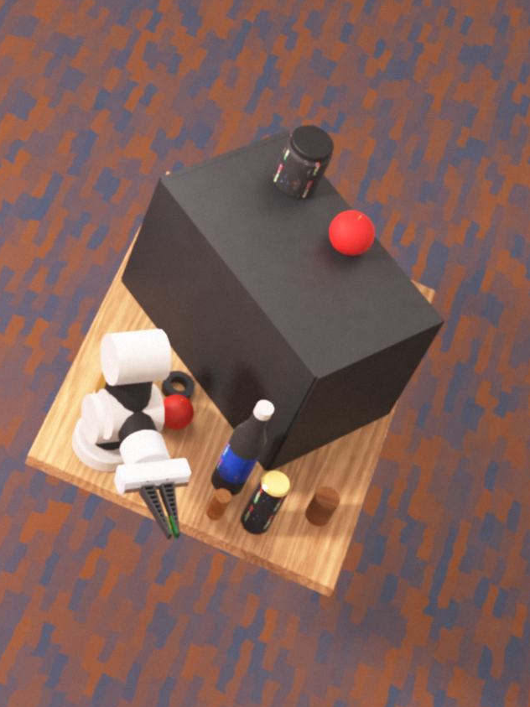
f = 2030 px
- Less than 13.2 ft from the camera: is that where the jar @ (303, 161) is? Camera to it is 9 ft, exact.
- yep
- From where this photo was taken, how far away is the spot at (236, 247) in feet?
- That's 8.9 ft.
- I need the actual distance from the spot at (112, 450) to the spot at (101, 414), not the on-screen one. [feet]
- I get 0.3 ft.
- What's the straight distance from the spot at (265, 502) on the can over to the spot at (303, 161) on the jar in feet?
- I get 1.5 ft.
